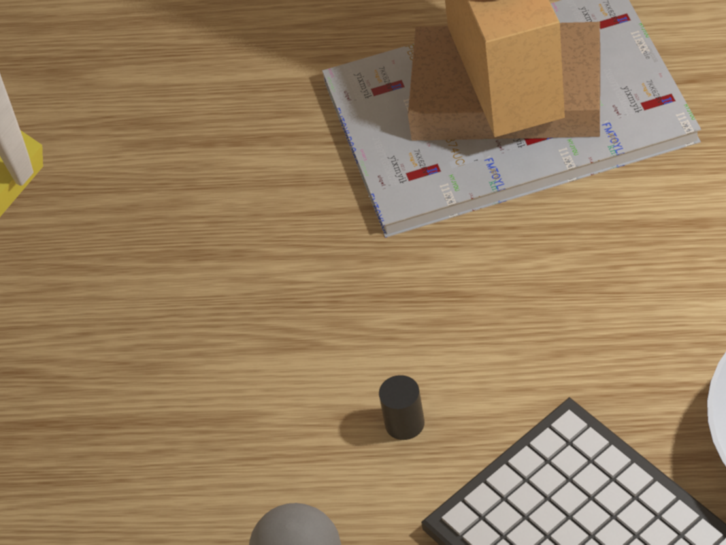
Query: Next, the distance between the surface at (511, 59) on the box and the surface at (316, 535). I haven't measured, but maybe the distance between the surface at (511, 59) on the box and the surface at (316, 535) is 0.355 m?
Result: 0.351 m.
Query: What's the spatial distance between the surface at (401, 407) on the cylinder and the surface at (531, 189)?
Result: 0.224 m.
